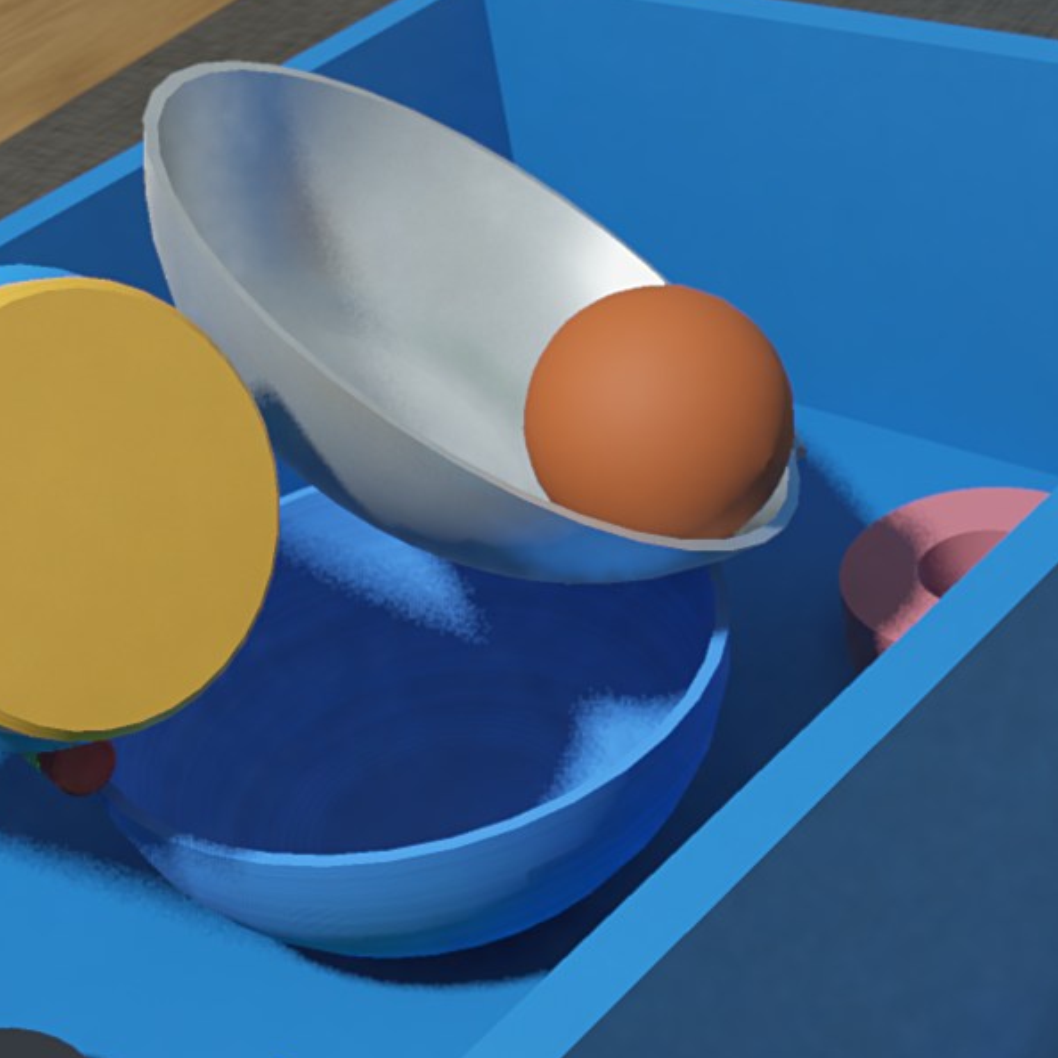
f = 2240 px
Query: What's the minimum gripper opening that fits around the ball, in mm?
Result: ~55mm
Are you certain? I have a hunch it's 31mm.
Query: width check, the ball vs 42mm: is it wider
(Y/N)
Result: Y
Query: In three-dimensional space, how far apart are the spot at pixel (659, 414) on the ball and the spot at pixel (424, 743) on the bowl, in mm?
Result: ~133mm
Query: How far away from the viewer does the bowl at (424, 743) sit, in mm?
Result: ~543mm
